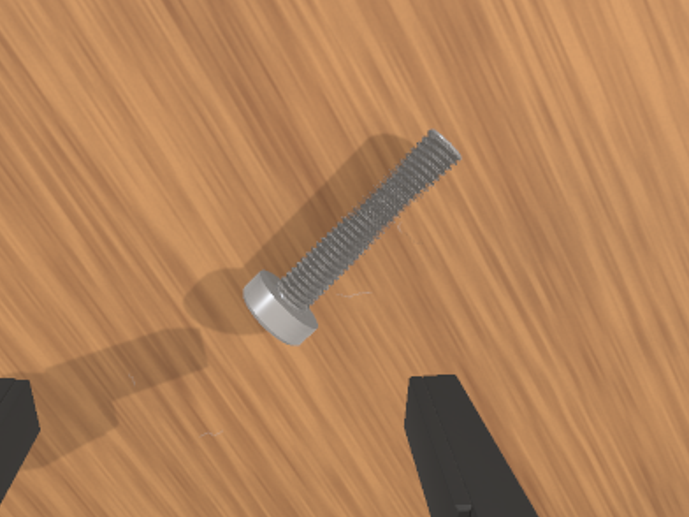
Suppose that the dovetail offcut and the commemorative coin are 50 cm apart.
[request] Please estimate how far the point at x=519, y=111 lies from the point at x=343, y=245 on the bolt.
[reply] It's about 5 cm.
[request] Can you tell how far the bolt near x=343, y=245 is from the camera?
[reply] It's about 13 cm away.
